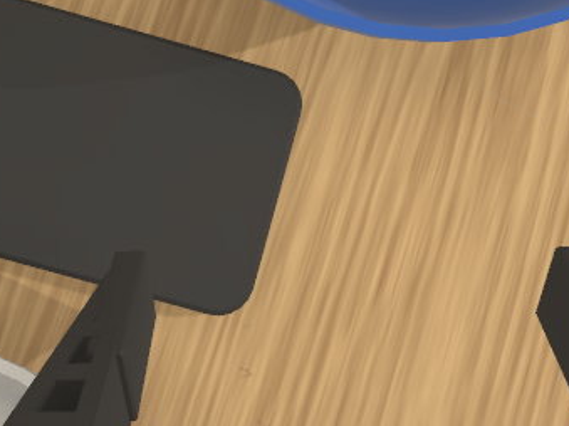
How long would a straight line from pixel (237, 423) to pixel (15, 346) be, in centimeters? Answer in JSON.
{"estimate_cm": 6.8}

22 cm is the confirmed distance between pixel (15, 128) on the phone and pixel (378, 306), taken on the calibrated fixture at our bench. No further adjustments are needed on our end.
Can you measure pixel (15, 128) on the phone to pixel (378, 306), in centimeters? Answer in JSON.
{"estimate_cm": 22}

